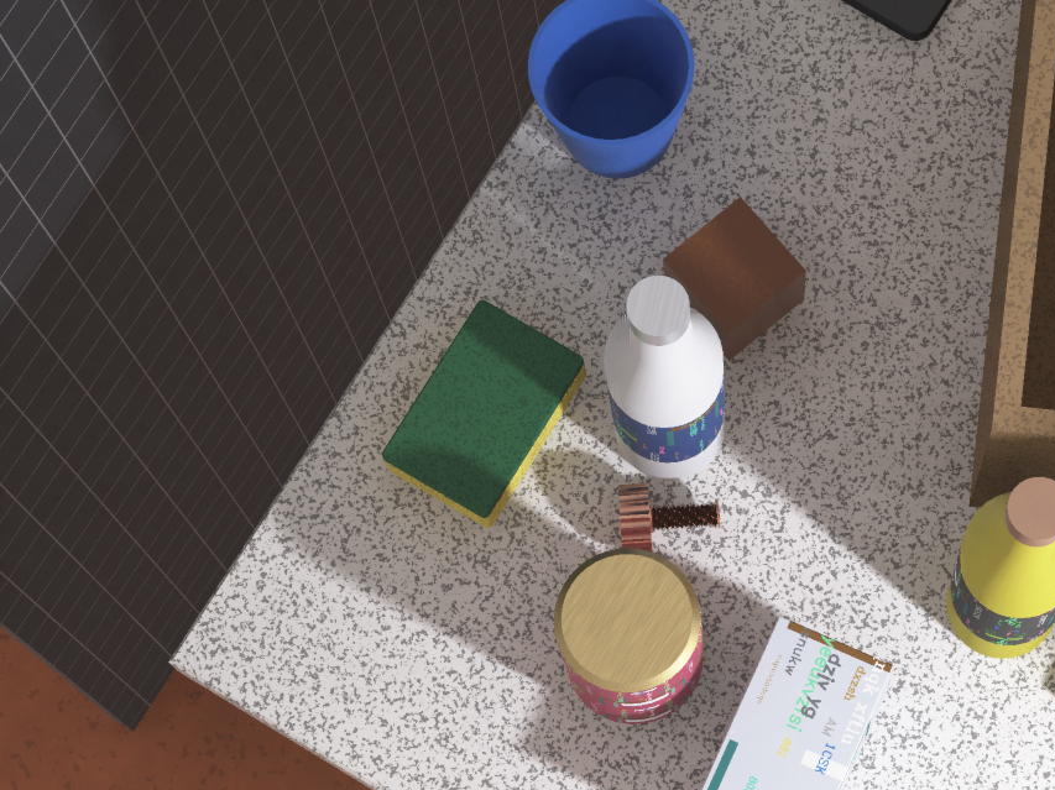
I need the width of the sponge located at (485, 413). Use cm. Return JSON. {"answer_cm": 7}
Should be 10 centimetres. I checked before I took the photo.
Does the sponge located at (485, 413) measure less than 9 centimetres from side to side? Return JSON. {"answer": false}
